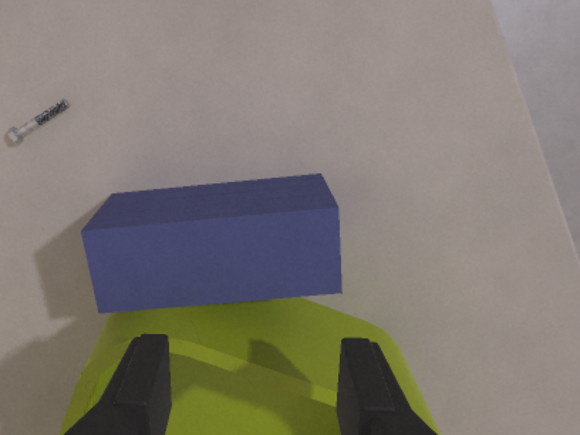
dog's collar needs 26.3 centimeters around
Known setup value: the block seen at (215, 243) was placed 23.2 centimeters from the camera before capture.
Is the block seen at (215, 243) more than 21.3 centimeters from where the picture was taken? Yes
